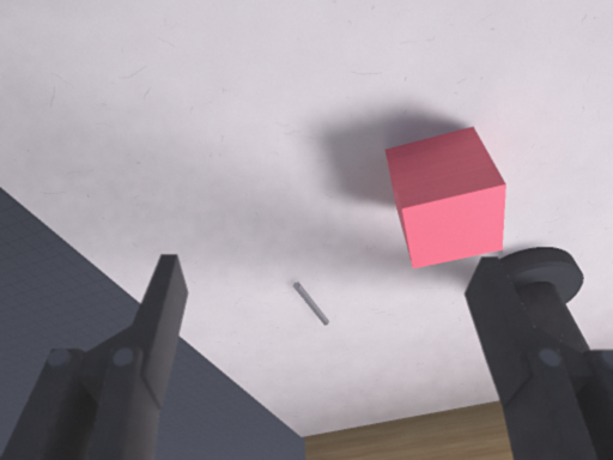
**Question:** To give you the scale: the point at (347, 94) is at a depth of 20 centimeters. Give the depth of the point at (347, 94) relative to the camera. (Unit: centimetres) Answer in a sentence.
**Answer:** The point at (347, 94) has a depth from the camera of 20cm.

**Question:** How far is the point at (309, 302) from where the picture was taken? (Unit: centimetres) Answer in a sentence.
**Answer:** Seen from the camera, the point at (309, 302) lies at a depth of 31.1cm.

